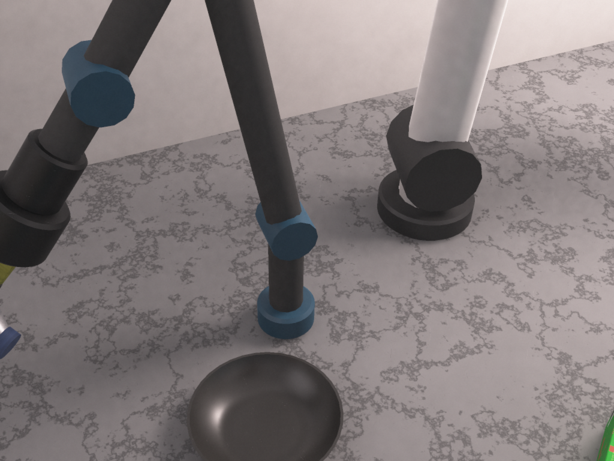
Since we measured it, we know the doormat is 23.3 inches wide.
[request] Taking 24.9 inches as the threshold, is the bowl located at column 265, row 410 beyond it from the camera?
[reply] yes
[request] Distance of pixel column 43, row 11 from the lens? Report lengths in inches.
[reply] 39.1 inches
